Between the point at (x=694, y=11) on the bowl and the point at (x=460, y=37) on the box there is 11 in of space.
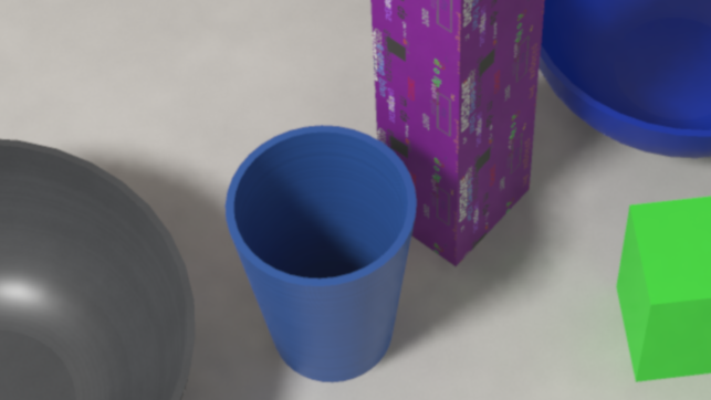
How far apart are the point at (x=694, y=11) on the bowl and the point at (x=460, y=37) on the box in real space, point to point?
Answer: 11 in
